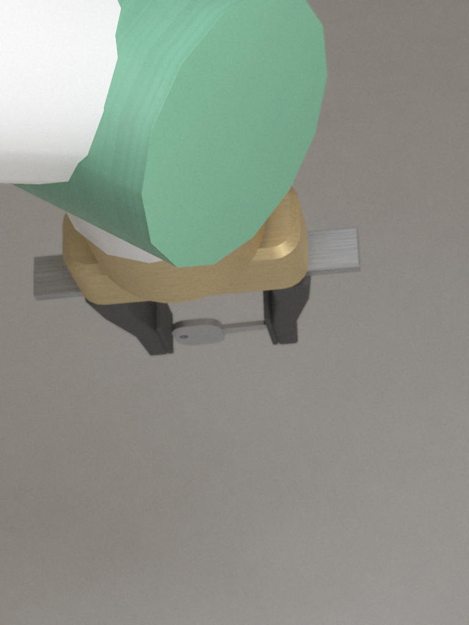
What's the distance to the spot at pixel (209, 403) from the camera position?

136.4 cm

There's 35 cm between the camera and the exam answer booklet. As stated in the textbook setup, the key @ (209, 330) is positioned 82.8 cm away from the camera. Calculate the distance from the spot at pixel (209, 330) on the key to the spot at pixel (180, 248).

22.9 cm

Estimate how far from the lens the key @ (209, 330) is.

82.8 cm

